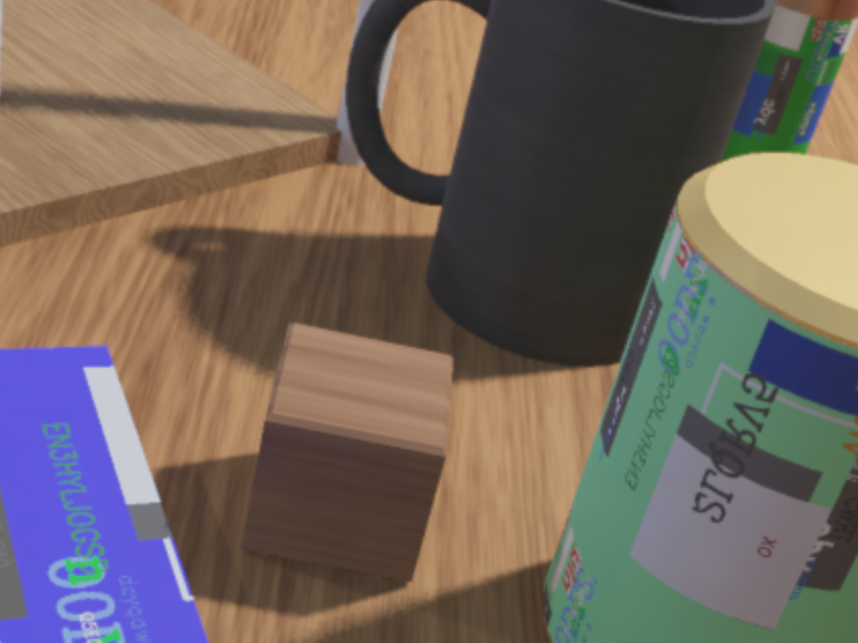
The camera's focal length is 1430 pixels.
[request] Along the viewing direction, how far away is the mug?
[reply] 378 mm
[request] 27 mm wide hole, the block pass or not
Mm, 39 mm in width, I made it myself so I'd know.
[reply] no
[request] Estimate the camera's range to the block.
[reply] 306 mm
